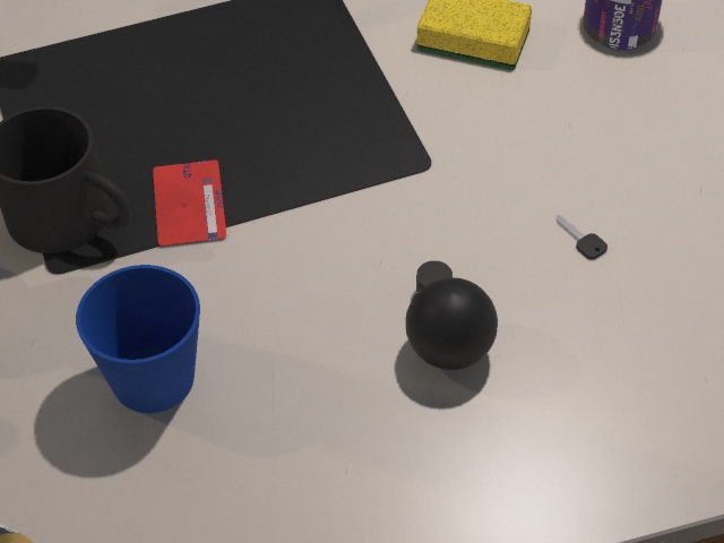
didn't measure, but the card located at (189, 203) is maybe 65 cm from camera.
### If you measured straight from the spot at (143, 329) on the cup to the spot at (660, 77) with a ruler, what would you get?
51 cm

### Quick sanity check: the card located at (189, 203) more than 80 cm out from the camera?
Yes

